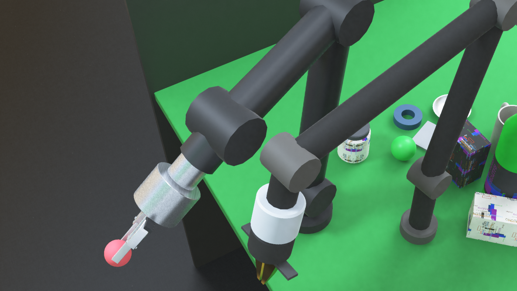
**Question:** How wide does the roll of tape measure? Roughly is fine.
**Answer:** 0.07 metres

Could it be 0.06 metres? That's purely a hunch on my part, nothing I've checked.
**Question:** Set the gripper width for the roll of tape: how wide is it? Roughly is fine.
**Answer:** 0.07 metres

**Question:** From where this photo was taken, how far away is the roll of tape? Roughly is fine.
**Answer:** 1.61 metres

